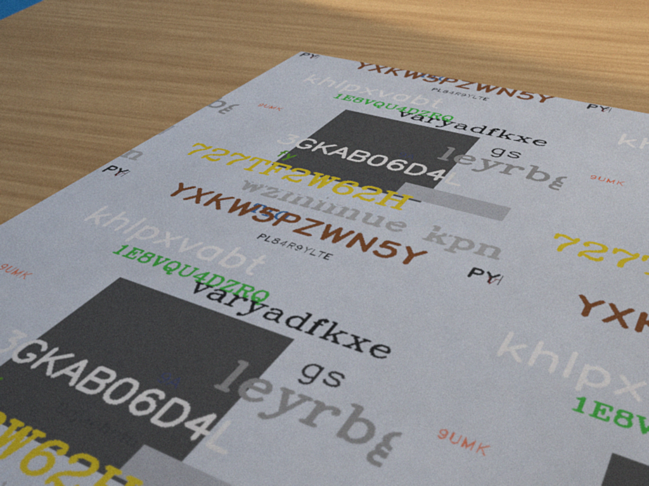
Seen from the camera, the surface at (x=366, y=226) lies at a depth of 0.24 meters.
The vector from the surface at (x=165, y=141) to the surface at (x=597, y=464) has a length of 0.19 meters.
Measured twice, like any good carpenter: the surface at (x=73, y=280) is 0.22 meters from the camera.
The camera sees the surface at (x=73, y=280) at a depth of 0.22 meters.
